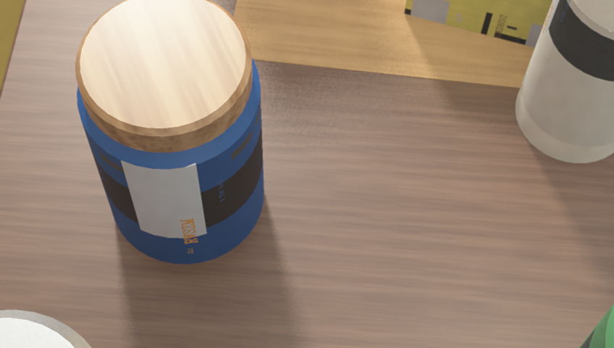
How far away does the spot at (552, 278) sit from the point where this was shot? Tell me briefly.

Estimated at 0.433 meters.

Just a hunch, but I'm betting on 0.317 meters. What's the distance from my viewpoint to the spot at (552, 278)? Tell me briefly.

Somewhere near 0.433 meters.

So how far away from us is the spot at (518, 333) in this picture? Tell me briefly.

0.421 meters from the camera.

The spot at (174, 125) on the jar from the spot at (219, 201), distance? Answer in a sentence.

It comes to 0.056 meters.

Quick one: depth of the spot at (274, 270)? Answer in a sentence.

It's roughly 0.432 meters from the lens.

